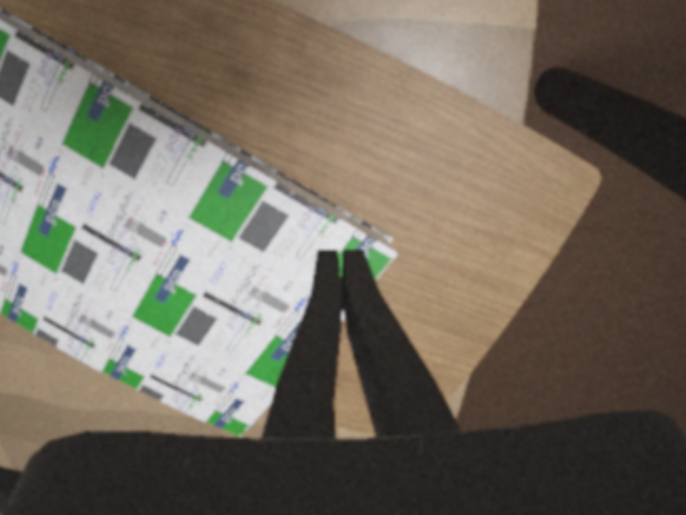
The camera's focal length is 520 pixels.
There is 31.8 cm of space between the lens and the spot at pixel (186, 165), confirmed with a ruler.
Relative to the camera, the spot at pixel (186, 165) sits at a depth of 31.8 cm.
